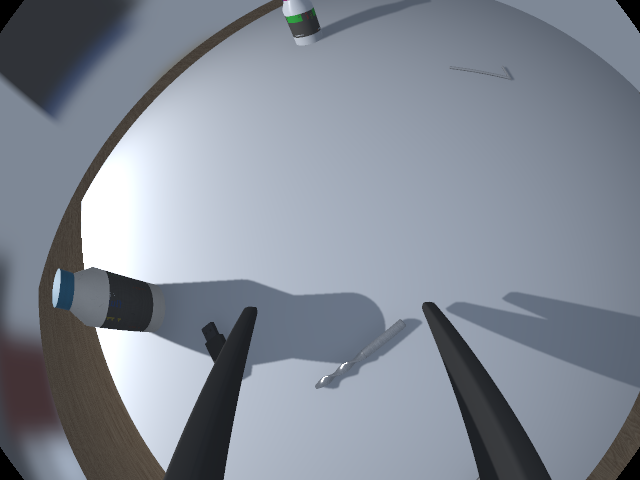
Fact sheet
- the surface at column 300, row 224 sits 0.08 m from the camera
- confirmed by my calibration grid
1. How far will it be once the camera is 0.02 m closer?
0.06 m
